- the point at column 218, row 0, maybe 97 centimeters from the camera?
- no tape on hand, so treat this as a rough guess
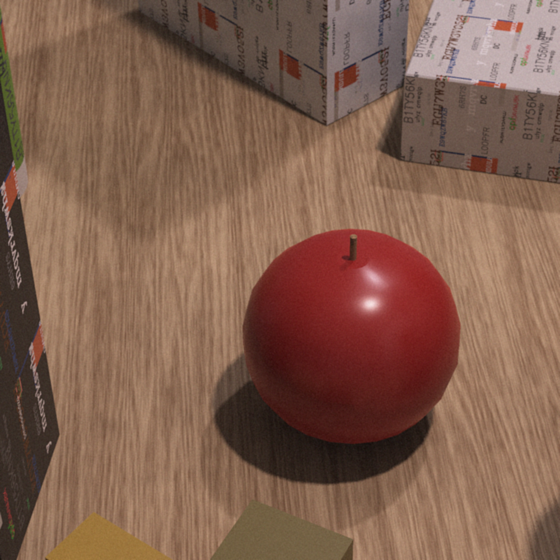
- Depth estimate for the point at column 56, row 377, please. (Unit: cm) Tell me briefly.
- It's roughly 57.7 cm from the lens.
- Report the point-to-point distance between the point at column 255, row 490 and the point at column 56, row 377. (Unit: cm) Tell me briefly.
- I'd say 10.2 cm.
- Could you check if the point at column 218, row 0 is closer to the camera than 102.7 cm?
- yep
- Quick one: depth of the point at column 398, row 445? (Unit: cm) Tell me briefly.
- I'd estimate 54.6 cm.
